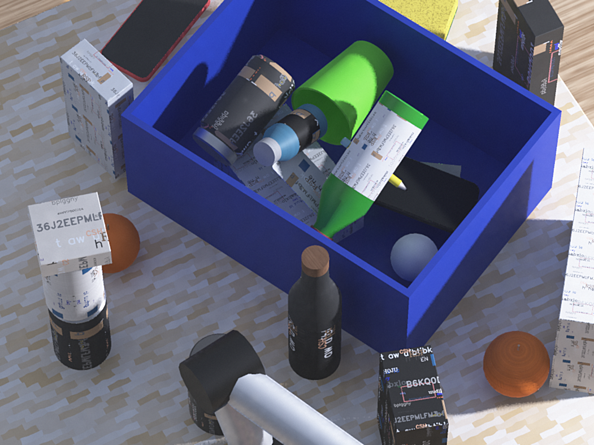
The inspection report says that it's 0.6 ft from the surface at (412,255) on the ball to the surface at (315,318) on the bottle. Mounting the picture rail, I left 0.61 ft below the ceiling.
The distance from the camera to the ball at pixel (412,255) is 11.4 ft.
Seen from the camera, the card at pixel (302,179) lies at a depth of 11.4 ft.
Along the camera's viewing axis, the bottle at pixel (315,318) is 11 ft out.
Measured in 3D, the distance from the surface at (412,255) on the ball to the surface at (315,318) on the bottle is 0.6 ft.
